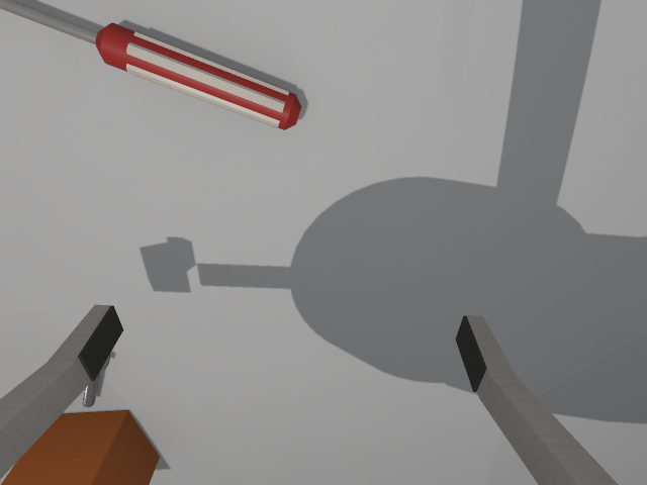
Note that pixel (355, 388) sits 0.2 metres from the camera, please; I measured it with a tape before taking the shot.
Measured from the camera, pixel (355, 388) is 0.2 metres away.
